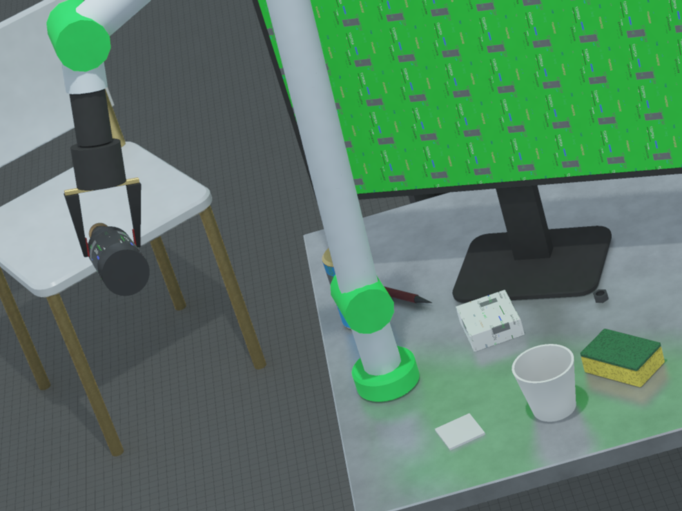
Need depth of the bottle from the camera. Close to 2.5 m.
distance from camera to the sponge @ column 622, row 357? That's 2.68 m.
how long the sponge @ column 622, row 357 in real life Looks like 0.1 m.
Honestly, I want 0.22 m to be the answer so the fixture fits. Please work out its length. Roughly 0.1 m at its longest.
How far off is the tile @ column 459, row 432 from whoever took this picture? 2.69 m or so.
